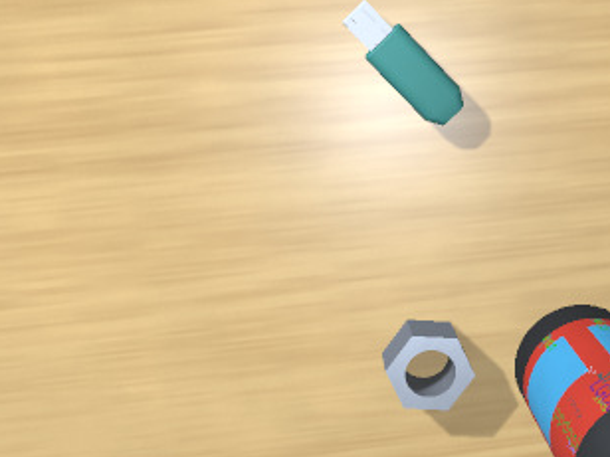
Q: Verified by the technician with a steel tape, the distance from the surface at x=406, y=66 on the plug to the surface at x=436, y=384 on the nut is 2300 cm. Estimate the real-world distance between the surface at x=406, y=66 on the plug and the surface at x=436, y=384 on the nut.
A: It looks closer to 13.4 cm, so I'd double-check that 2300 cm.
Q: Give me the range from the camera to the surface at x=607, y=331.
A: 29.6 cm
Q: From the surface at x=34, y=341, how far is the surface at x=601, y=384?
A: 22.2 cm
